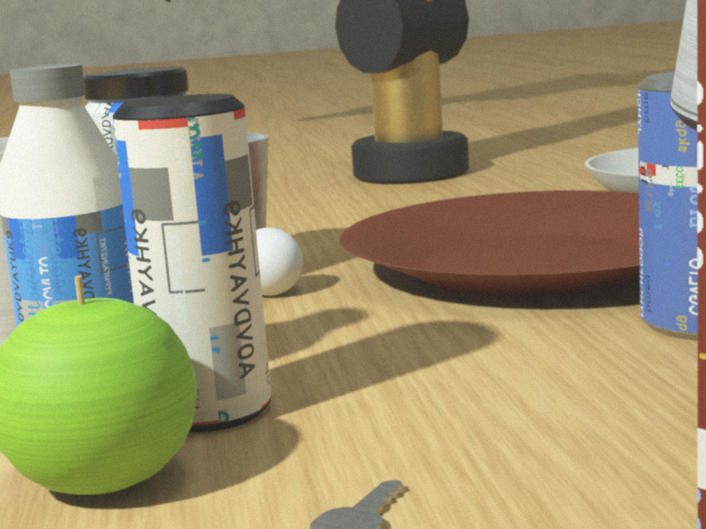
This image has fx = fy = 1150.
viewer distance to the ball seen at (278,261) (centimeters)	65.9
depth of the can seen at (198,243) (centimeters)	45
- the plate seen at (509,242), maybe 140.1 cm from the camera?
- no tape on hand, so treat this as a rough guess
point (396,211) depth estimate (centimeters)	78
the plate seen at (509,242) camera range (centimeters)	75.5
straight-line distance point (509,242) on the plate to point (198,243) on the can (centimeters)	34.6
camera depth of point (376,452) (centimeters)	43.9
